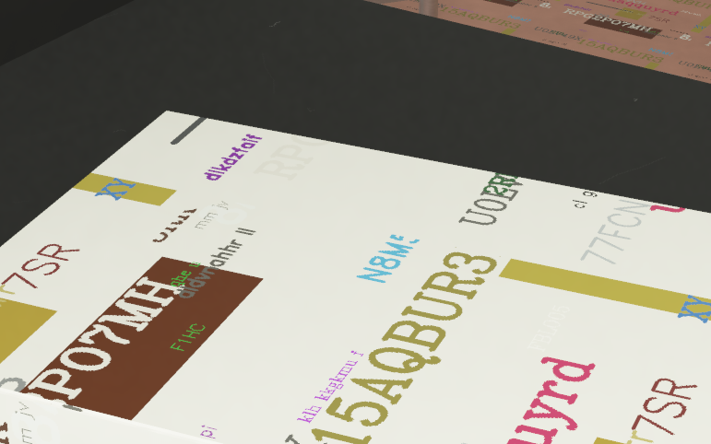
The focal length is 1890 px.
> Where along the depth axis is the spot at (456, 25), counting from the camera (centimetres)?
About 78 centimetres
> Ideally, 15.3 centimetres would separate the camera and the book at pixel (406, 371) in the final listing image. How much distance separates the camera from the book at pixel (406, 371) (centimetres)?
About 48.5 centimetres
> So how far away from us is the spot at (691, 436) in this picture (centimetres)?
About 46 centimetres
